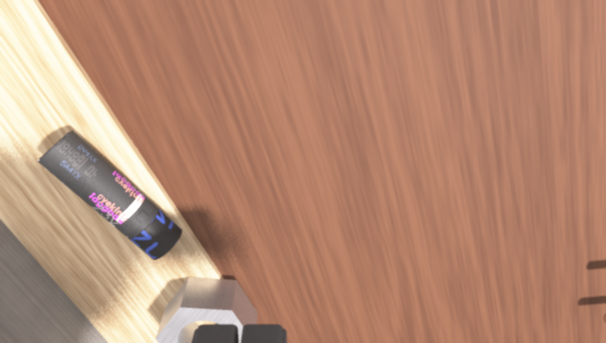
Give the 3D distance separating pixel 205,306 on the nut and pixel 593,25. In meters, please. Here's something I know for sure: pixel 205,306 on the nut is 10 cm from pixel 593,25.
0.1 m.

